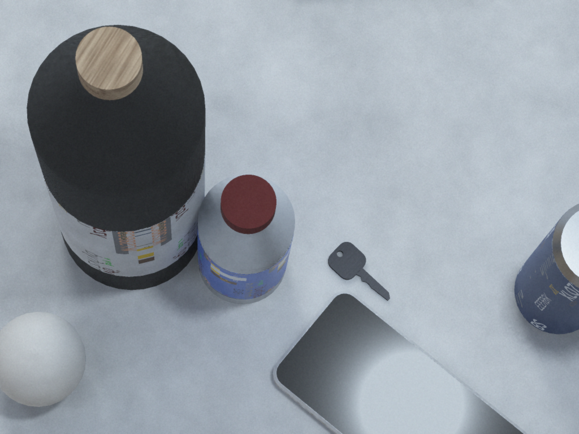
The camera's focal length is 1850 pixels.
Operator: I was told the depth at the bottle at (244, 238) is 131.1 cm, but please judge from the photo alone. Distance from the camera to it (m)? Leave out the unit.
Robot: 1.006
